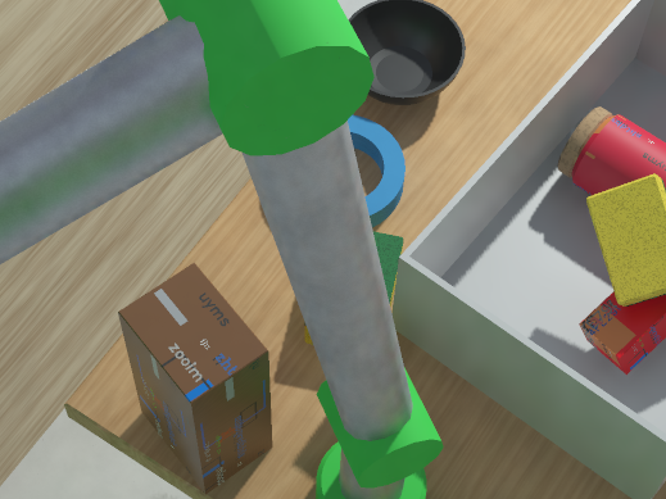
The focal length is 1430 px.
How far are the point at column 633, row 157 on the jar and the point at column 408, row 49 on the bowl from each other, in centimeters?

25.8

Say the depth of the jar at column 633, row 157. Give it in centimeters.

123.6

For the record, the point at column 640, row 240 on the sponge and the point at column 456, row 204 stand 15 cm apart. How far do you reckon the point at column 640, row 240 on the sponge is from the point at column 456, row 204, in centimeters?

15

